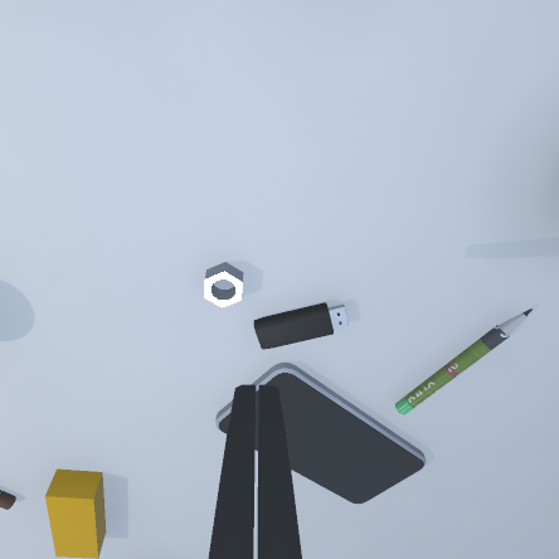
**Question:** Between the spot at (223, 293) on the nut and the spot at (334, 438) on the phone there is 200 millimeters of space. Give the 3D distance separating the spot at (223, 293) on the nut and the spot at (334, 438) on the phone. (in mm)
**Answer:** 200 millimeters, as you mentioned.

